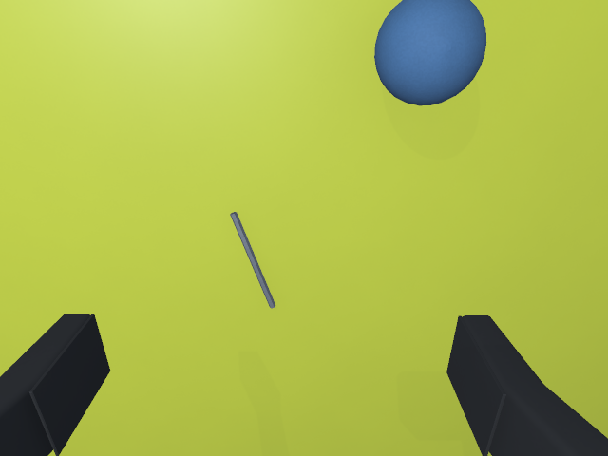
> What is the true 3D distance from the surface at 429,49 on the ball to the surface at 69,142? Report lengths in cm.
15.5
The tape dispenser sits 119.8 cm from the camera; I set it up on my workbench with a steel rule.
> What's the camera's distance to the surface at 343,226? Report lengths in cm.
19.3
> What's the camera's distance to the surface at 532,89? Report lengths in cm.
17.1
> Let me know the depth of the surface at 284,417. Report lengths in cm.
24.1
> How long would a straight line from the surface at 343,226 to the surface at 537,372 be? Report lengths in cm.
15.7
